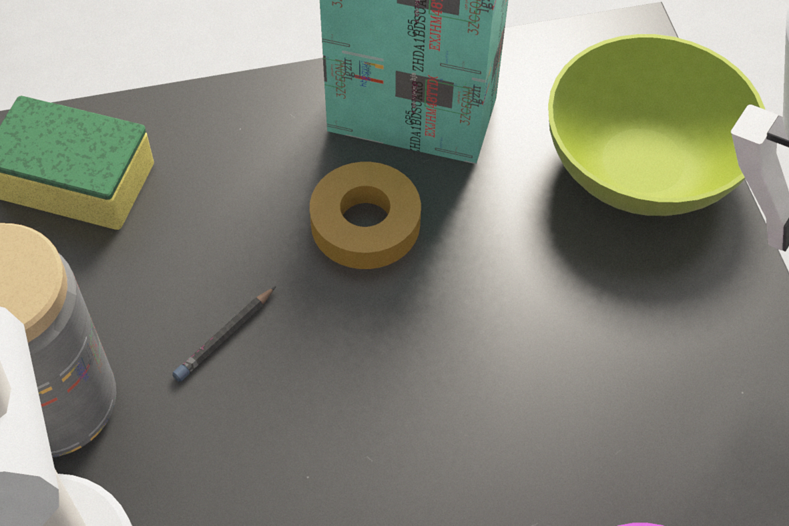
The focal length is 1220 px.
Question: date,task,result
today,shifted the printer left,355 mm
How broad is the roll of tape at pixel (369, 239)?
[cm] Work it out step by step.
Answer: Distance from the camera ≈ 76.7 cm
Opposite edges: (310, 215), (420, 215)
Span in pixels = 420 - 310 = 110 px
True span = distance from the camera × span in pixels / focal length = 76.7 × 110 / 1220 = 6.9 cm
